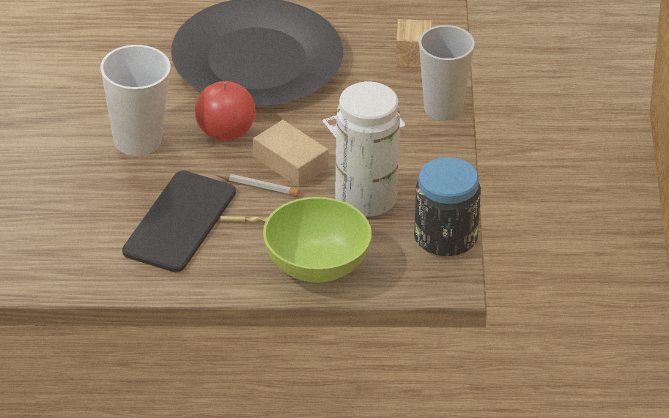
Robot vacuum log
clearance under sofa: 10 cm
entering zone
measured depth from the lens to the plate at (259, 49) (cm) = 427
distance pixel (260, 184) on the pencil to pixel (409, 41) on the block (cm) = 29
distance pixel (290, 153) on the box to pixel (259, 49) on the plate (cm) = 23
